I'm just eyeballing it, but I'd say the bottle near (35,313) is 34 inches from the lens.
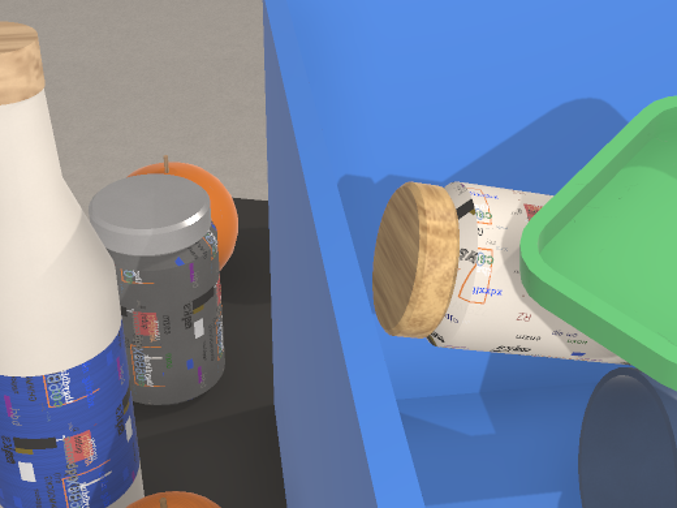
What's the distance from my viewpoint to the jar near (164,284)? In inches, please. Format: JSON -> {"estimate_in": 19.2}
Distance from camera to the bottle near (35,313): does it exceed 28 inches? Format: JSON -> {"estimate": false}
